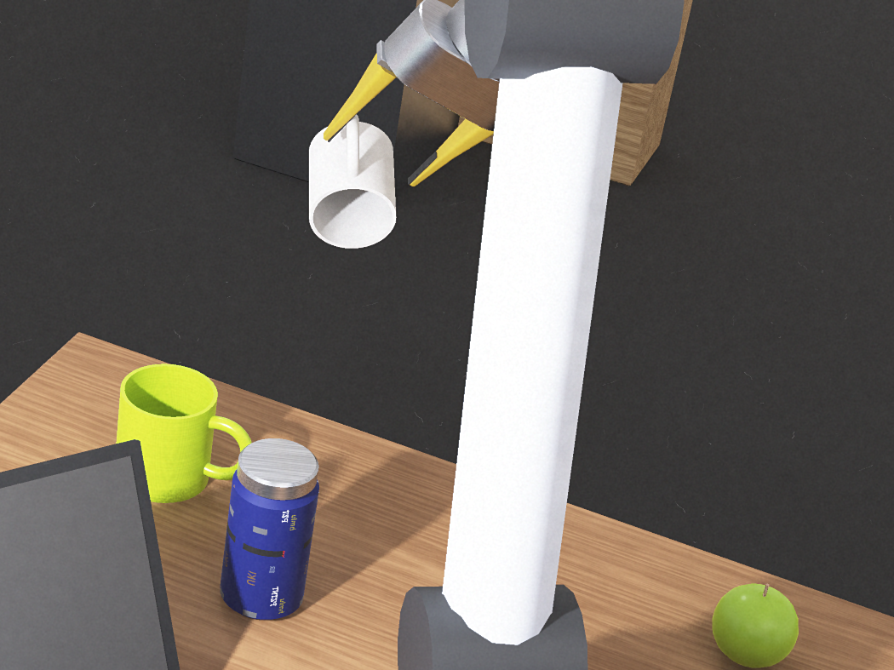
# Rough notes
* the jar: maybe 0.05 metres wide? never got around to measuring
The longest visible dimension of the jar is 0.13 metres.
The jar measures 0.06 metres across.
